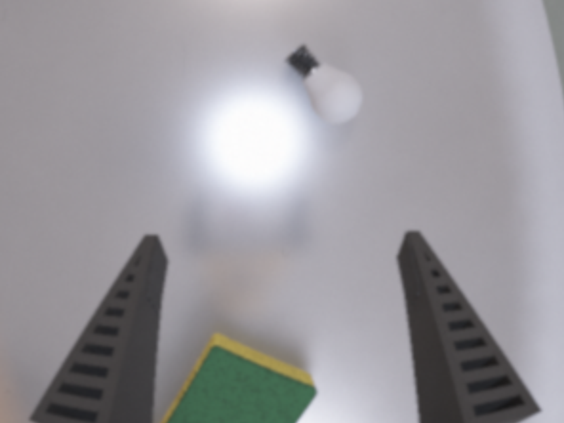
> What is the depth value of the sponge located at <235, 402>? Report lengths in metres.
Around 0.244 metres
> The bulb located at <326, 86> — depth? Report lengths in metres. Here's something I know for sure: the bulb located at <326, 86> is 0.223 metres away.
0.223 metres
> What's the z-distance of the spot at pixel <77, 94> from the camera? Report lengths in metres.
Around 0.234 metres
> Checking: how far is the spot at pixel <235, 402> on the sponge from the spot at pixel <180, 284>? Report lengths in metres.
Around 0.08 metres
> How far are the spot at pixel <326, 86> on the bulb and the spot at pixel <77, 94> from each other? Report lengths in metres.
Around 0.151 metres
